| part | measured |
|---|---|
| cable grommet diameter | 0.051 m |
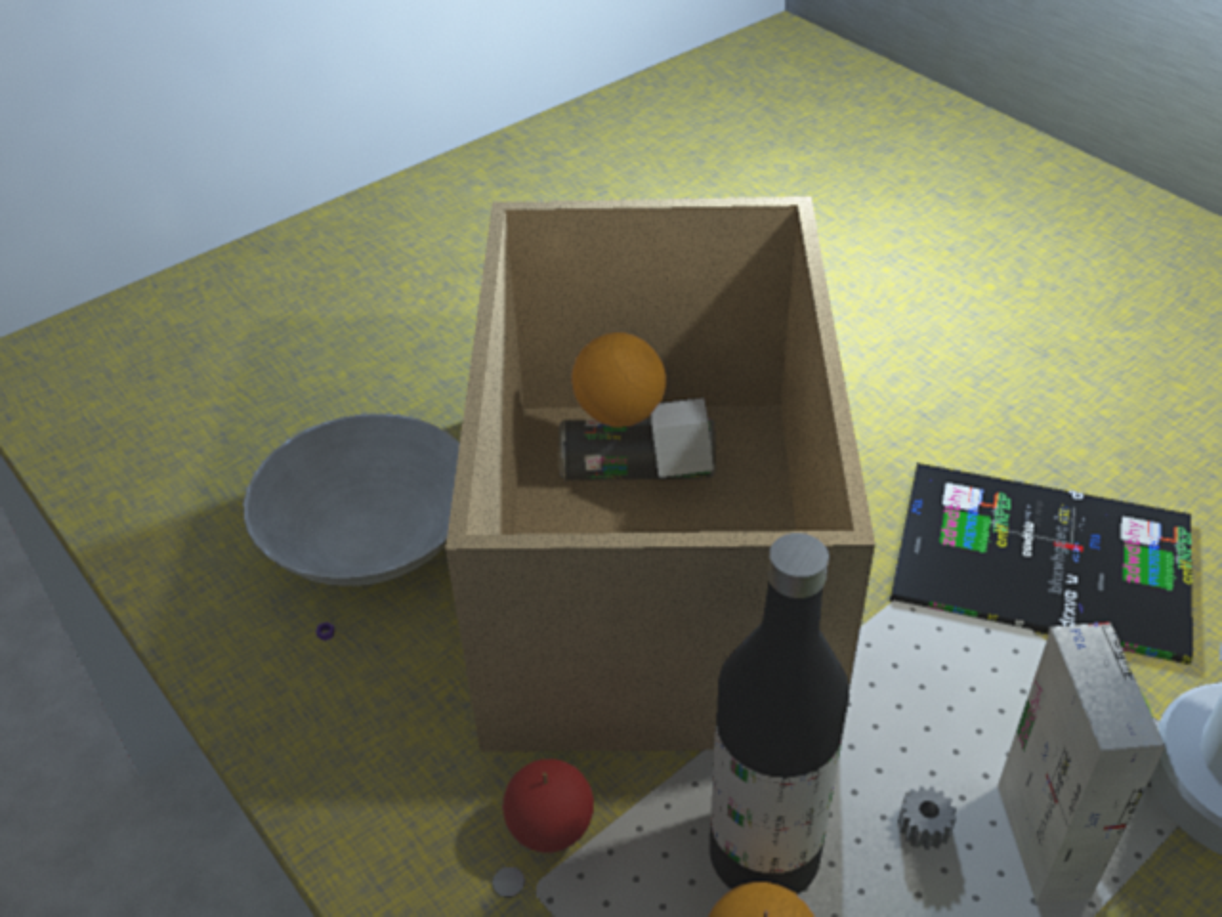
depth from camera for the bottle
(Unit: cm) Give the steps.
Actual size ≈ 7.2 cm
Opposite edges: (716, 708), (844, 717)
Size in pixels = √((844 − 716)² + (717 − 708)²) = 128 px
Focal length ≈ 1290 px
Distance from the camera = focal length × actual size ÷ size in pixels = 1290 × 7.2 ÷ 128 = 72.6 cm
